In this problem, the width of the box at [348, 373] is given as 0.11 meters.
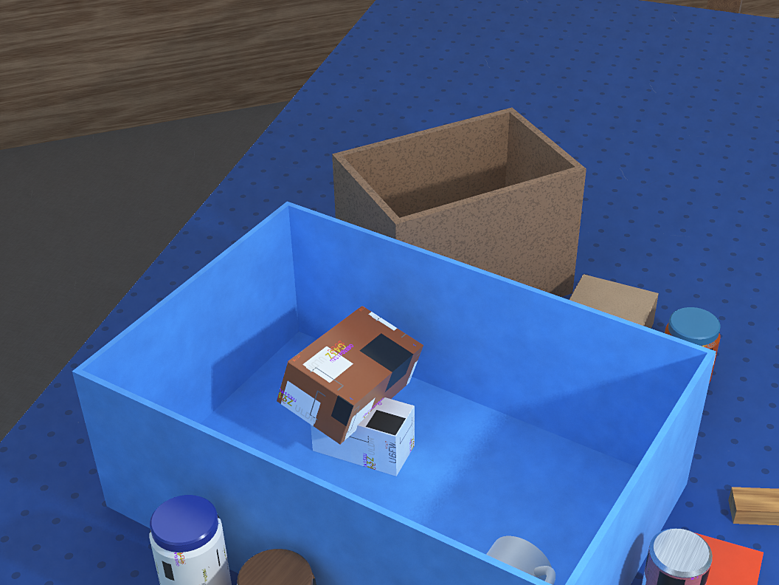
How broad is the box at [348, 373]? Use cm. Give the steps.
True span: about 11.0 cm (as stated)
There's nothing to calculate: the width is 11.0 cm.
